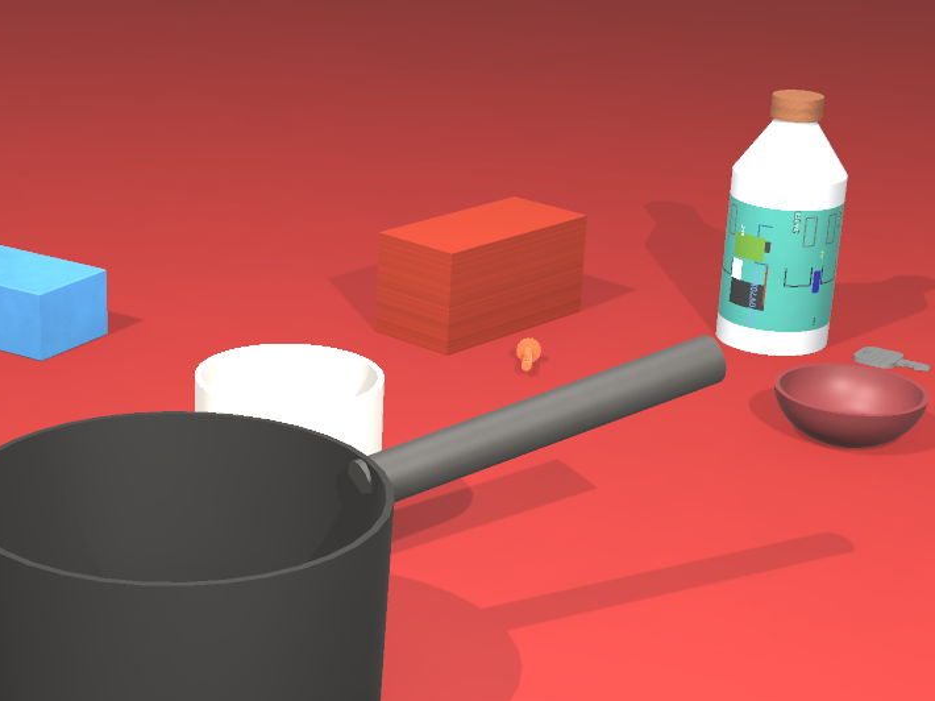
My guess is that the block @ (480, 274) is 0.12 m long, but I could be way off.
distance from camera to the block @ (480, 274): 1.231 m.
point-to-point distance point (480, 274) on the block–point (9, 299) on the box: 0.28 m.
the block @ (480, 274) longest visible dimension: 0.141 m.
